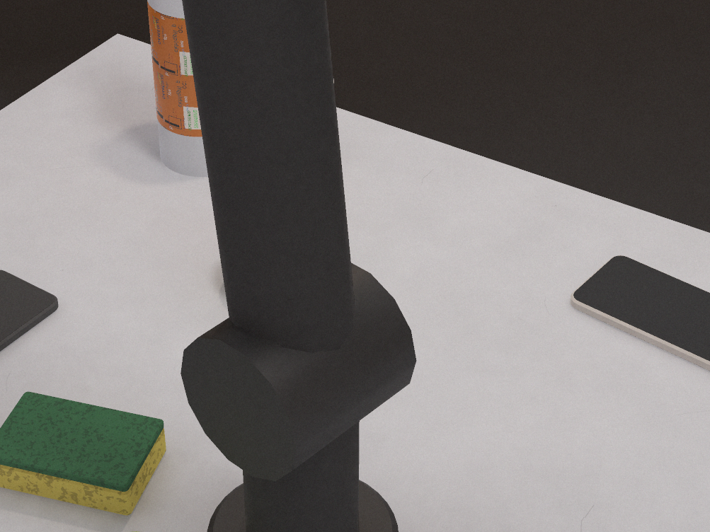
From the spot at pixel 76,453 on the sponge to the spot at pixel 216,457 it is 3.8 in.
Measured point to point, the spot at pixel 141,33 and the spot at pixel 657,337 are 70.8 in apart.
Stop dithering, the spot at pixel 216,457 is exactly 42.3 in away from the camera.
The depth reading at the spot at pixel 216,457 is 42.3 in.
